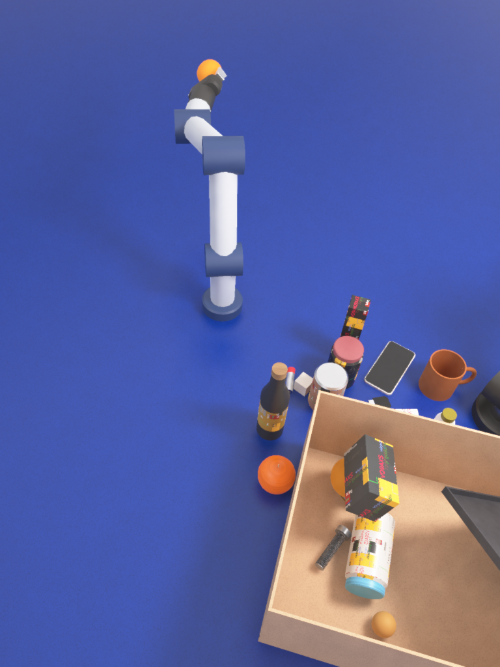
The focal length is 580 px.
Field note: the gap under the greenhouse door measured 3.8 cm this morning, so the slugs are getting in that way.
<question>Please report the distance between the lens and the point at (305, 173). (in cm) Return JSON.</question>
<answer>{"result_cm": 187.5}</answer>
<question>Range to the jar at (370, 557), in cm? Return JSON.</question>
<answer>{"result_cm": 104}</answer>
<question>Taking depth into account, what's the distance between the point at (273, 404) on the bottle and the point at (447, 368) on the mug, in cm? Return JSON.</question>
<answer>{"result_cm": 47.9}</answer>
